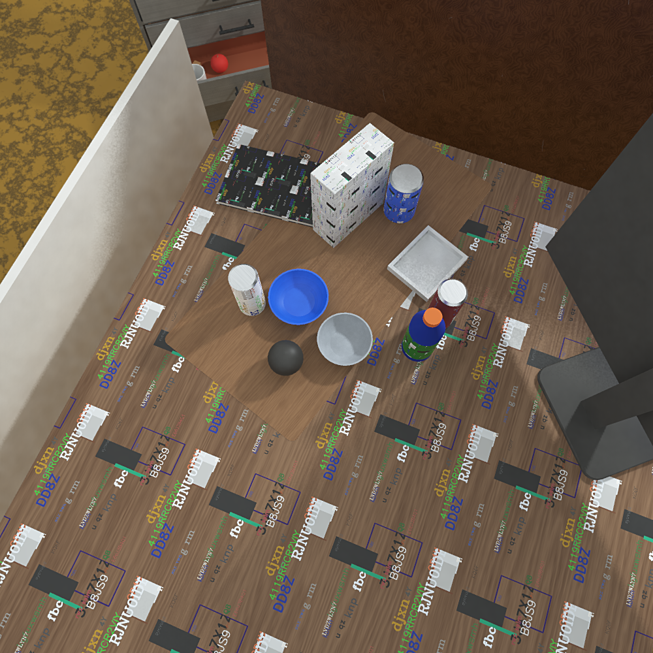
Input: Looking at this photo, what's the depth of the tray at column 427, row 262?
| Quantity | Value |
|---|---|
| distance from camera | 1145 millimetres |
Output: 1145 millimetres
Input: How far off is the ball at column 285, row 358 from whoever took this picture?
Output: ~1012 millimetres
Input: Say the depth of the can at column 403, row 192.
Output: ~1066 millimetres
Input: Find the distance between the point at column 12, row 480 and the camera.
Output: ~1246 millimetres
